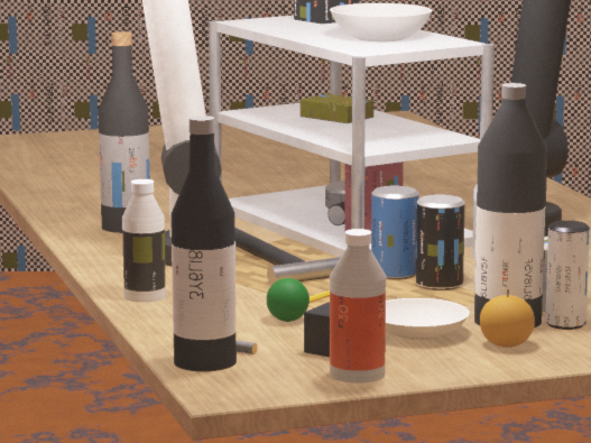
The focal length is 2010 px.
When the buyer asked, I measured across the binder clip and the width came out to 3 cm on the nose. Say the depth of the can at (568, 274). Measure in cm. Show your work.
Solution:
Real span ≈ 5.1 cm
Edge pixels: (547, 274), (588, 275)
Span in the image = √((588 − 547)² + (275 − 274)²) = 41 px
Distance from the camera = focal length × real span / span in the image = 2010 × 5.1 / 41 = 250.0 cm
